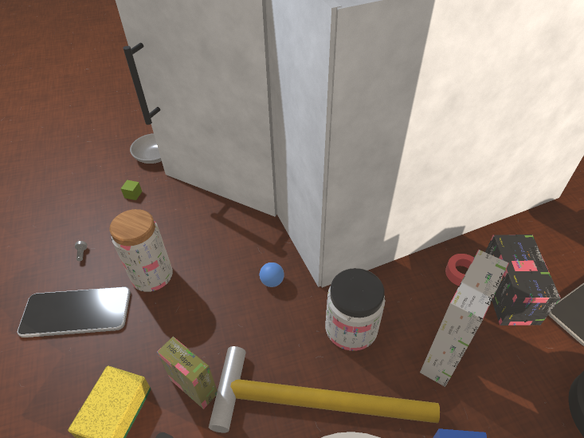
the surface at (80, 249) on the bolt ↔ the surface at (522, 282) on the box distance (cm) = 71
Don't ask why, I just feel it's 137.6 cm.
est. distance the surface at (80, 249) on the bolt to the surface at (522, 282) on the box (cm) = 71
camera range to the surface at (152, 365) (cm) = 67.9
